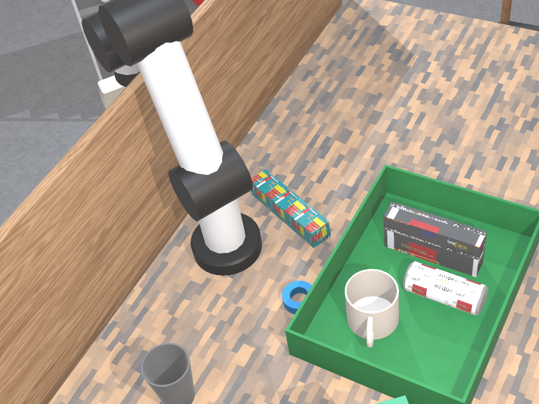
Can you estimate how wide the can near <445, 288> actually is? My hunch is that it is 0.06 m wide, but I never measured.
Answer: Approximately 0.05 m
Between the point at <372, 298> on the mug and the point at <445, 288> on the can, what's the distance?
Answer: Approximately 0.13 m
